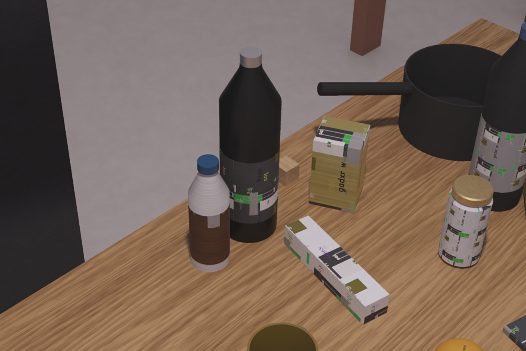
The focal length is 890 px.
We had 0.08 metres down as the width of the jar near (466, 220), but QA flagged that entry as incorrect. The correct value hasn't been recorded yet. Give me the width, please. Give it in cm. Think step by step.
Depth ≈ 128.7 cm
Opposite edges: (444, 216), (486, 225)
Size in the image = √((486 - 444)² + (225 - 216)²) = 43 px
Actual size = depth · size in the image / focal length = 128.7 · 43 / 890 = 6.2 cm
